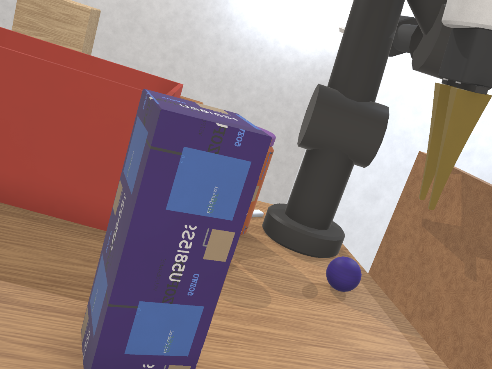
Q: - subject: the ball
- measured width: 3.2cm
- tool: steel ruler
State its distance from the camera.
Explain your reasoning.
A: Physical size ≈ 3.2 cm (given)
Opposite edges: (326, 274), (361, 274)
Apparent size = 361 − 326 = 35 px
Focal length ≈ 490 px
Depth = focal length × physical size / apparent size = 490 × 3.2 / 35 = 44.8 cm
